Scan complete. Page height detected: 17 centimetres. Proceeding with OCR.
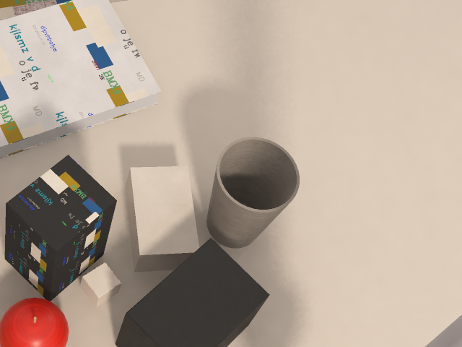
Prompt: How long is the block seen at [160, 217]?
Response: 10.8 centimetres.

